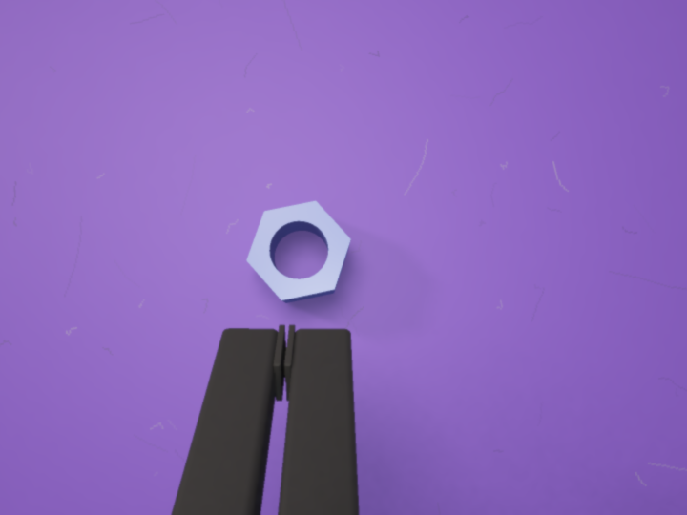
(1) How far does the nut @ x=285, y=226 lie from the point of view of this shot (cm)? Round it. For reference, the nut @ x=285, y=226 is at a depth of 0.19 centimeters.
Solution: 0.19 centimeters can't be right. It looks like about 19 centimeters.
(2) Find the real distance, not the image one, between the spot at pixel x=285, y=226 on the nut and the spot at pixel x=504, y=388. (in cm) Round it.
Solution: About 10 centimeters
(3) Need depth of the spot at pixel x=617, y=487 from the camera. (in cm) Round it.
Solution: About 19 centimeters
